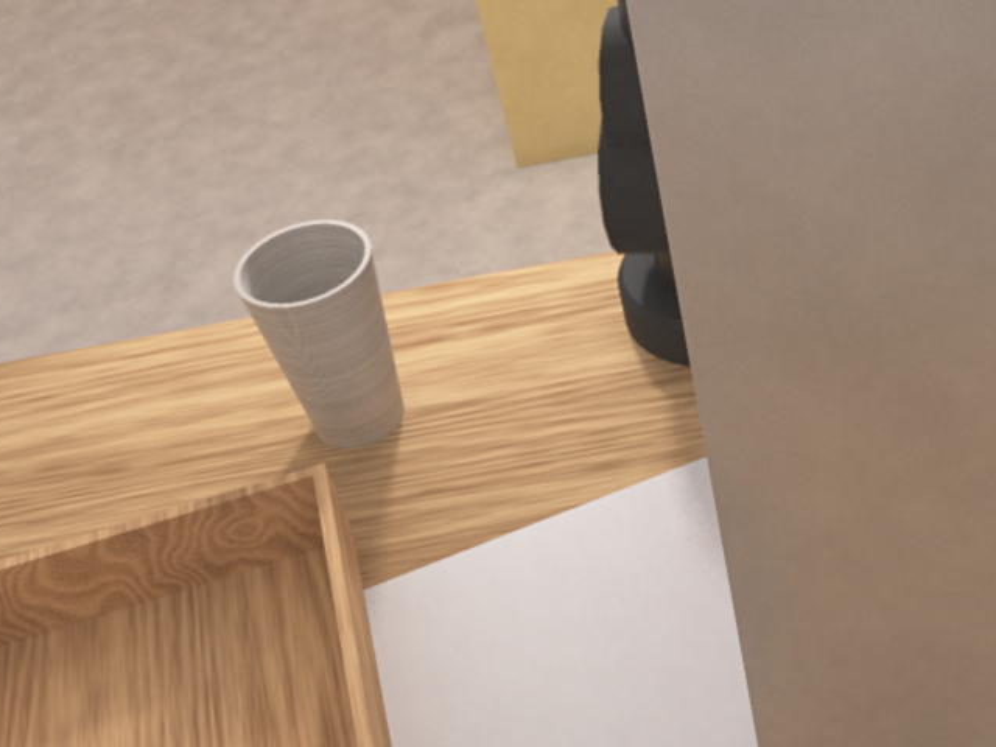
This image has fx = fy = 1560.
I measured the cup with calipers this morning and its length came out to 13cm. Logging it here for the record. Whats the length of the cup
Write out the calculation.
Real size ≈ 13.0 cm, as given
Answer: 13.0 cm
